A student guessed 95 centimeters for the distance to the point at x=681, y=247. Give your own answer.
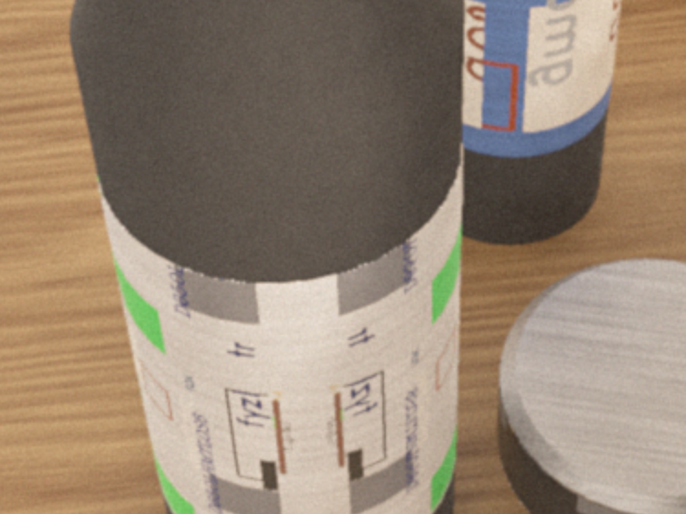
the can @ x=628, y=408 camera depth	45 centimeters.
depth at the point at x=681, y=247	53 centimeters.
